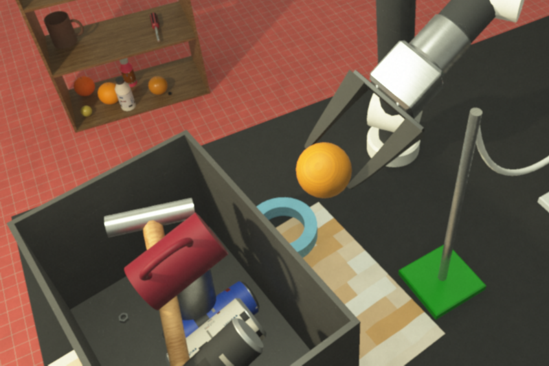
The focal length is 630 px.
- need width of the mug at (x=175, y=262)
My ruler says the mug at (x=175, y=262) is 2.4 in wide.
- 2.4 in
